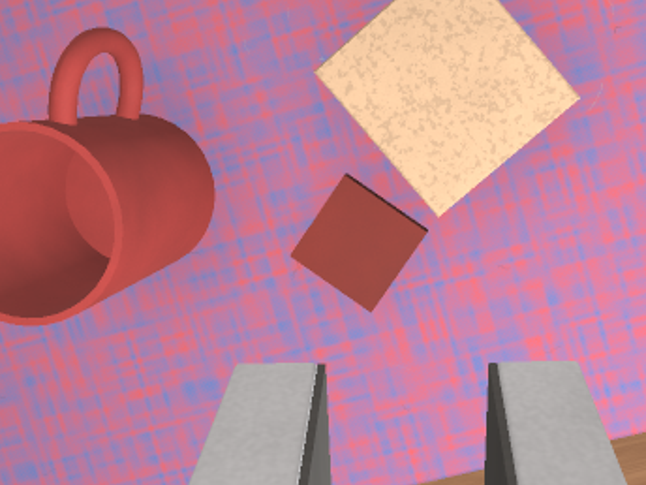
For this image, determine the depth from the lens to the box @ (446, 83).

Approx. 34.7 centimeters

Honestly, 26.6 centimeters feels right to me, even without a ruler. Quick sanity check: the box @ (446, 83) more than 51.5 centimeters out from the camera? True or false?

False

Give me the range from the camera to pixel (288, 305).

Approx. 41.5 centimeters

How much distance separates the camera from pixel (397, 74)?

Approx. 35 centimeters

